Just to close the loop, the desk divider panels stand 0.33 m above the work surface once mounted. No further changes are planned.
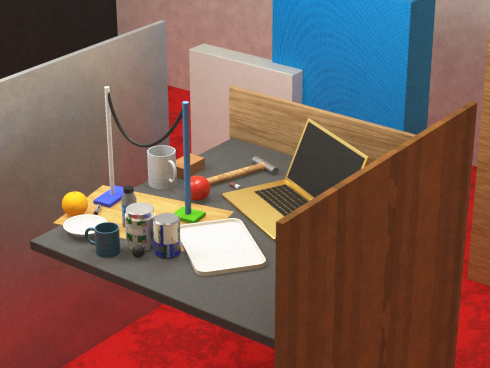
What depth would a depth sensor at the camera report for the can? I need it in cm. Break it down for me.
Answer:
Actual size ≈ 7.3 cm
Edges: (153, 236), (180, 235)
Size in pixels = √((180 − 153)² + (236 − 235)²) = 27 px
Focal length ≈ 1200 px
Depth = focal length × actual size / size in pixels = 1200 × 7.3 / 27 = 324.4 cm
